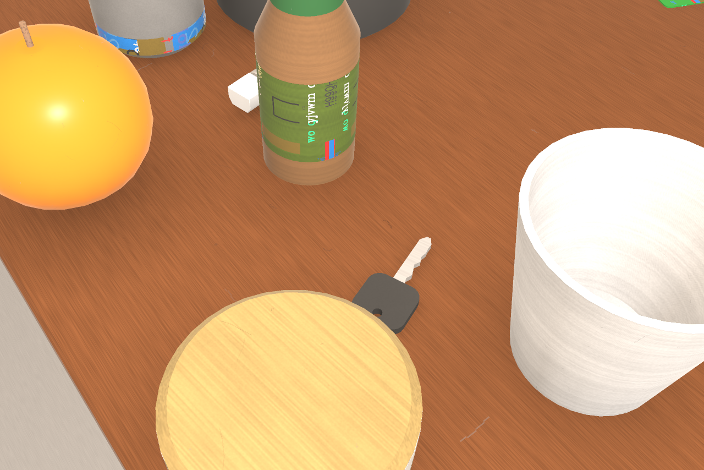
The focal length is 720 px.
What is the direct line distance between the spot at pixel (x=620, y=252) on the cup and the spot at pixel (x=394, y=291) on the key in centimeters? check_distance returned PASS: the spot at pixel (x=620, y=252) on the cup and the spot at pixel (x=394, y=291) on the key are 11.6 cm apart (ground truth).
11.6
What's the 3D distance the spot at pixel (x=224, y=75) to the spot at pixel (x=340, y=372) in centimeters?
27
